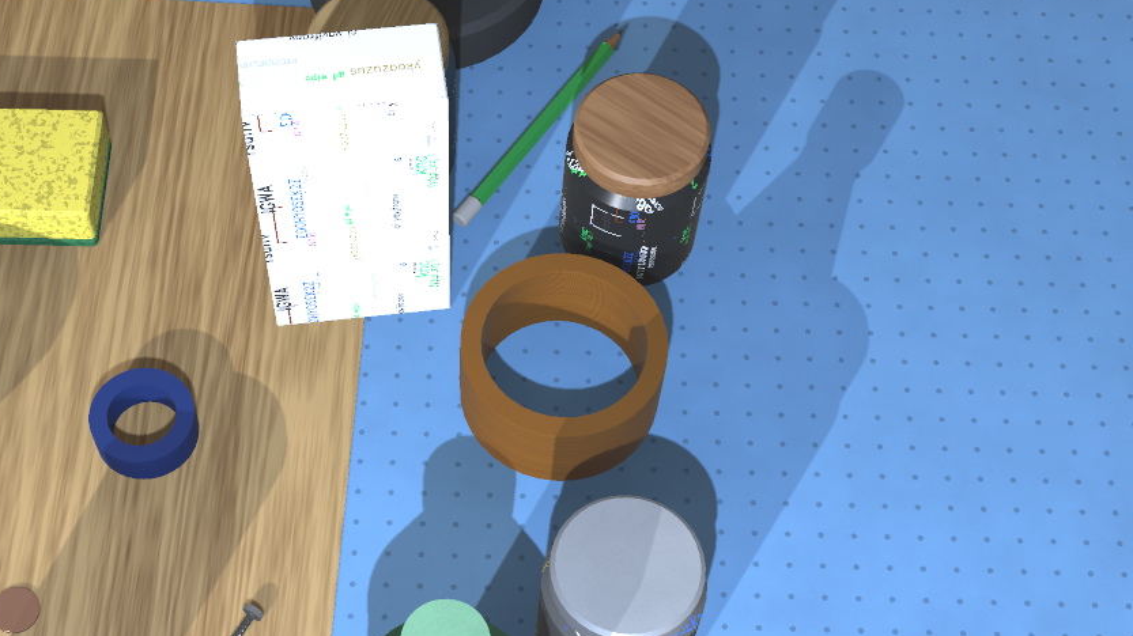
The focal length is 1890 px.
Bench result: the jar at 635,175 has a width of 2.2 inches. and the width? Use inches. 2.2 inches
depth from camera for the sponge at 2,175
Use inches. 31.1 inches
